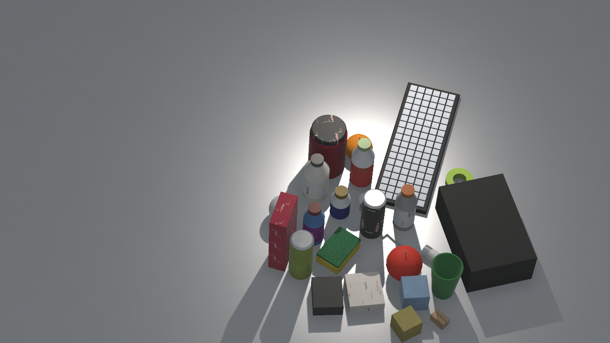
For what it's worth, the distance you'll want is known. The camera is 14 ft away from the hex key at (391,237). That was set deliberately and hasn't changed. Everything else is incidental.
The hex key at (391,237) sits 14 ft from the camera.
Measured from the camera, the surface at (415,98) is 14.8 ft away.
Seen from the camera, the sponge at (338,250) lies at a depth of 13.8 ft.
